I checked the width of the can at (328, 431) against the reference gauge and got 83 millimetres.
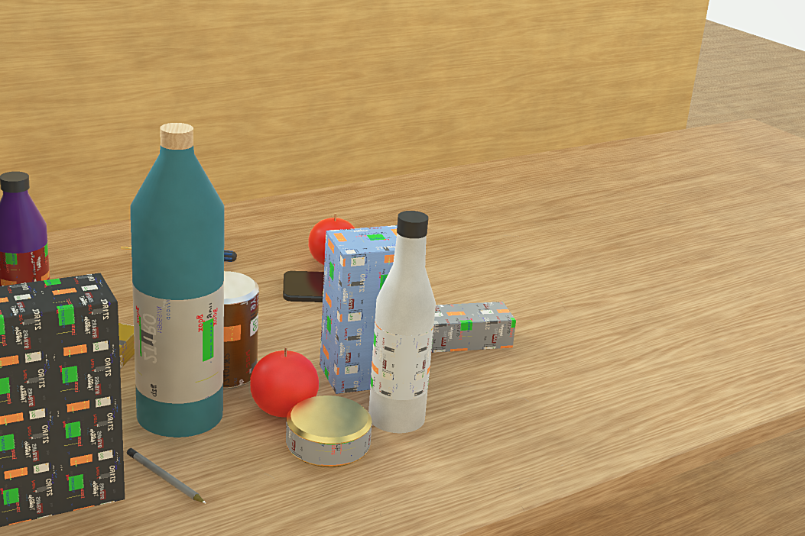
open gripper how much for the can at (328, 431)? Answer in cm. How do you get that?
Physical span ≈ 8.3 cm (as stated)
So the width is 8.3 cm.
